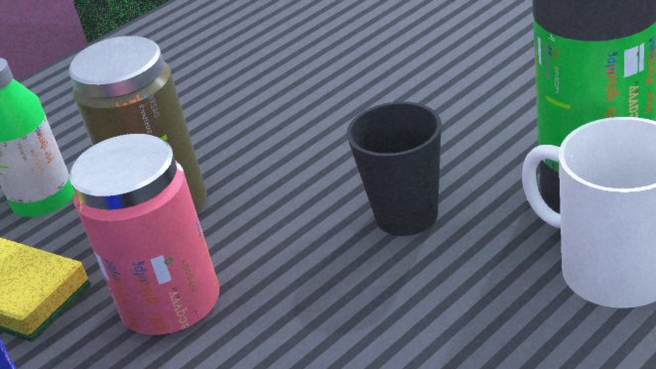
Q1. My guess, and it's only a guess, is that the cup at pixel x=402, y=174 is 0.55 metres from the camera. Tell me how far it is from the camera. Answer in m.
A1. approx. 0.753 metres

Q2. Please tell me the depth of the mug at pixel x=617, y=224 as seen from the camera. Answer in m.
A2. approx. 0.67 metres

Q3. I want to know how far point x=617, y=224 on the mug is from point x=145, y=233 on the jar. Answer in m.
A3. approx. 0.305 metres

